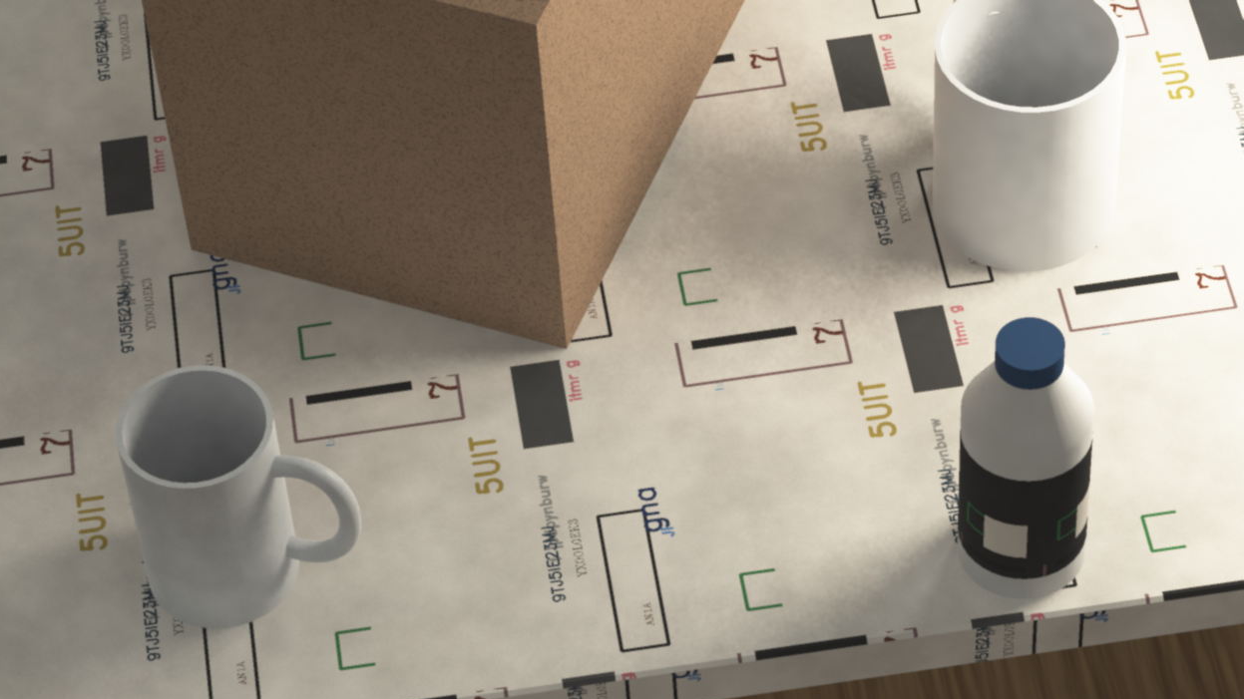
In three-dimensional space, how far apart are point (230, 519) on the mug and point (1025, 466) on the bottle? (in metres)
0.35

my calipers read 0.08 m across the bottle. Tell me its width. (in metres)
0.08

